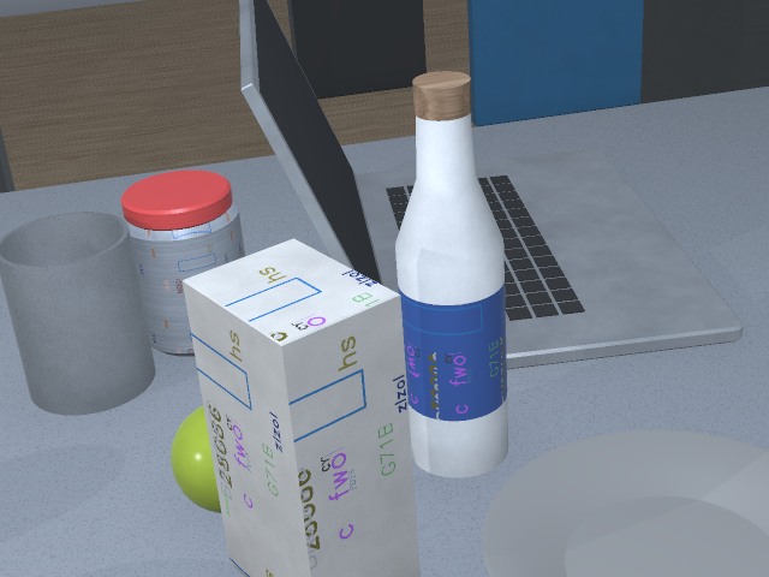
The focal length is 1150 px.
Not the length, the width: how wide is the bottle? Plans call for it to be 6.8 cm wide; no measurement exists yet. about 5.8 cm
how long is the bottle about 23.5 cm
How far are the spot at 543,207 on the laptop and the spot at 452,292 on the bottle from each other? about 38.2 cm
